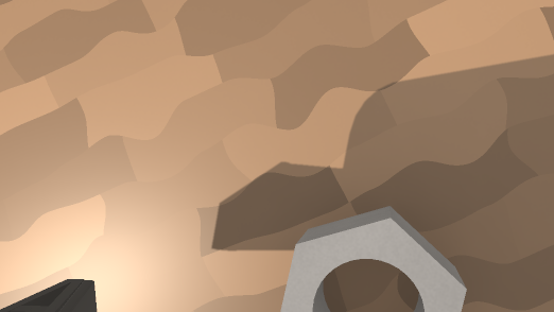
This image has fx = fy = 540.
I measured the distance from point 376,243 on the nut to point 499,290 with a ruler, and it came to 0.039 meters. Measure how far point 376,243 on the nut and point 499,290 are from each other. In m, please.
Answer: 0.039 meters
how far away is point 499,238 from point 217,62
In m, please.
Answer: 0.085 meters
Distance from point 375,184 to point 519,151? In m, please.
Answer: I get 0.036 meters.
